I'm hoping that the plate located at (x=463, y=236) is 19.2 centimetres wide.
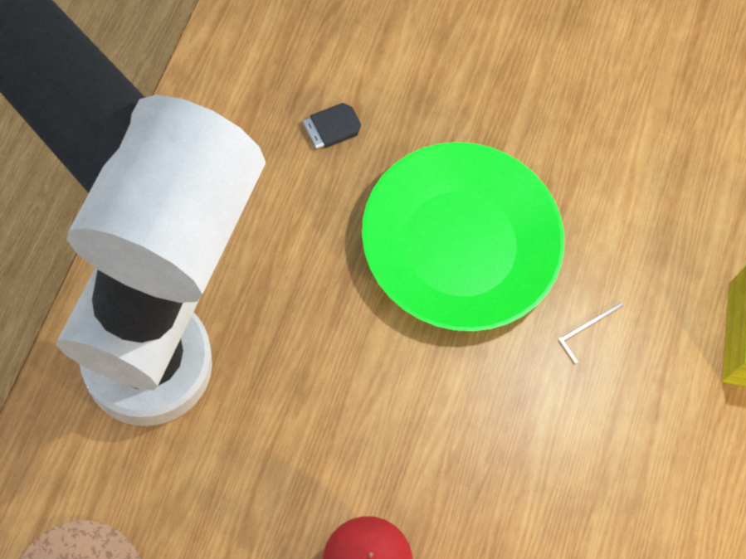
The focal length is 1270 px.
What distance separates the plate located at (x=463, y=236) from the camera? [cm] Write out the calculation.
True size ≈ 16.6 cm
Opposite edges: (368, 198), (558, 274)
Apparent size = sqrt((558 - 368)^2 + (274 - 198)^2) = 205 px
Distance = focal length * true size / apparent size = 1270 * 16.6 / 205 = 102.8 cm
